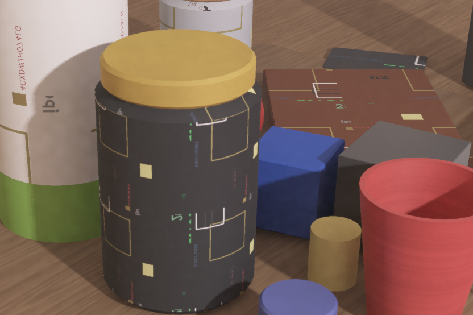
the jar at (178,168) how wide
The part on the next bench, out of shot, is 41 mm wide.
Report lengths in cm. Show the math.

Depth ≈ 53.4 cm
Endpoints: (98, 171), (257, 171)
Size in pixels = 257 - 98 = 159 px
Focal length ≈ 1000 px
Physical size = depth * size in pixels / focal length = 53.4 * 159 / 1000 = 8.5 cm
